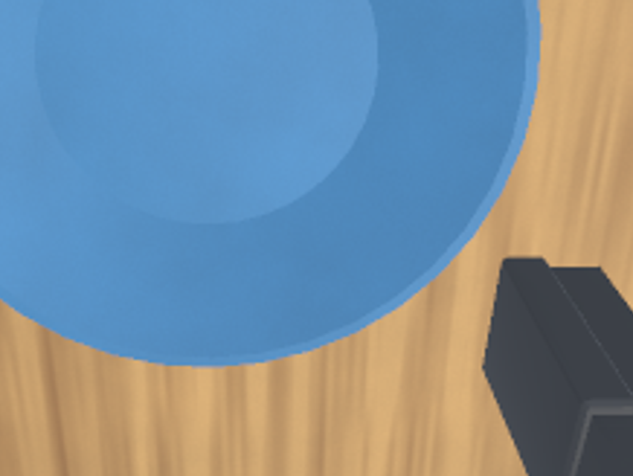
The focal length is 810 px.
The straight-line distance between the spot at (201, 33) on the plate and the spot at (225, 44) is 0.6 cm.
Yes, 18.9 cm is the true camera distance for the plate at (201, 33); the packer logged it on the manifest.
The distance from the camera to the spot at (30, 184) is 19.4 cm.
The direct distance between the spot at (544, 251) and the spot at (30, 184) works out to 14 cm.
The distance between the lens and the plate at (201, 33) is 18.9 cm.
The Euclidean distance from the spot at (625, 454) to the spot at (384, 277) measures 13.2 cm.
